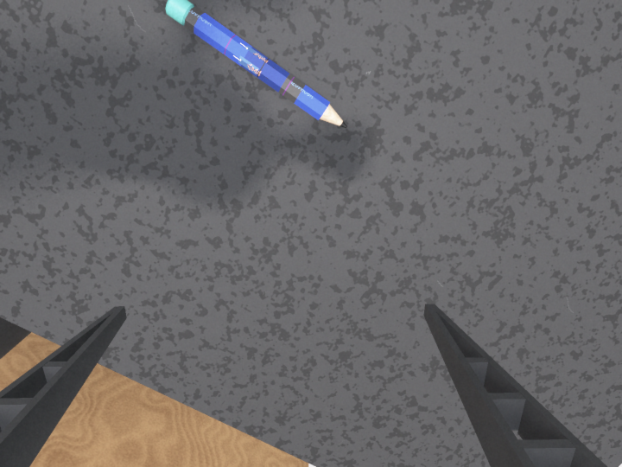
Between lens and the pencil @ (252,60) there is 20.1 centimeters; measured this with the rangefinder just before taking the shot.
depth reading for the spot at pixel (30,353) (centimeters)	61.3
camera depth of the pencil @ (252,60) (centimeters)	20.1
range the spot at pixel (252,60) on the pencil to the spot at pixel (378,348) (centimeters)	18.8
